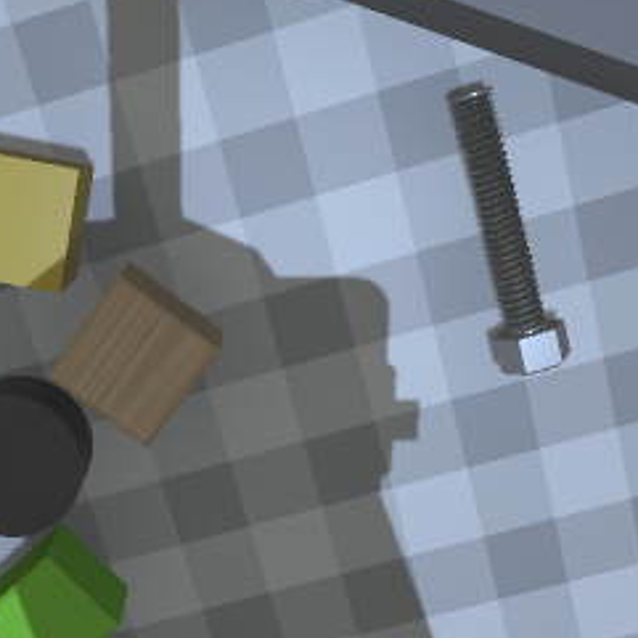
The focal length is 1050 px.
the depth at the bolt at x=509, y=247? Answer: The bolt at x=509, y=247 sits about 0.266 m away.
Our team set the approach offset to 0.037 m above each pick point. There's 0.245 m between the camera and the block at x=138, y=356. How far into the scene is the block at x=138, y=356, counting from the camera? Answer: No need to estimate: it's 0.245 m.
